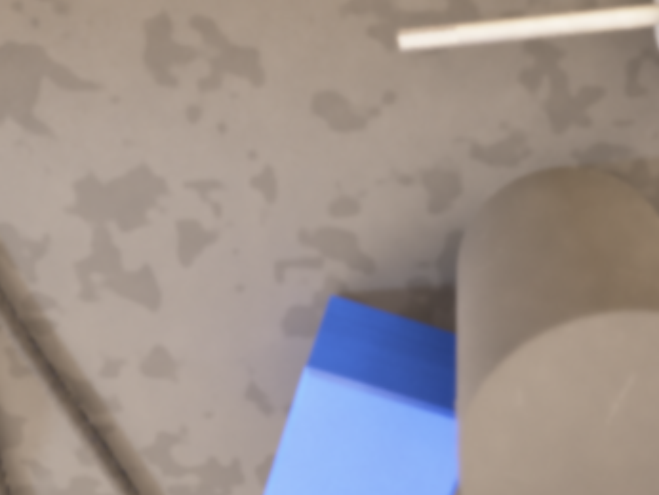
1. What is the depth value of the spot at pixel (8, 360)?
19.4 cm.
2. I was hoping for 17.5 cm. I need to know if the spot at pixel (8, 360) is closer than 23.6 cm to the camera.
Yes.
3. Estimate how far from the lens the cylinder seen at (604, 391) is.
10.3 cm.
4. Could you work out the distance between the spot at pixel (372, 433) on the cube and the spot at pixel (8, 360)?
8.8 cm.
